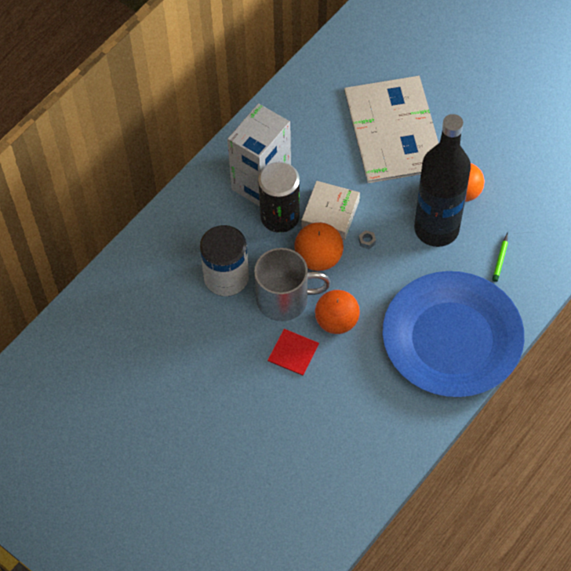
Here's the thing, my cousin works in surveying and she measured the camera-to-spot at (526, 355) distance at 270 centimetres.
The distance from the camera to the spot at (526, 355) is 270 centimetres.
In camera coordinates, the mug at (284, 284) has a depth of 201 centimetres.
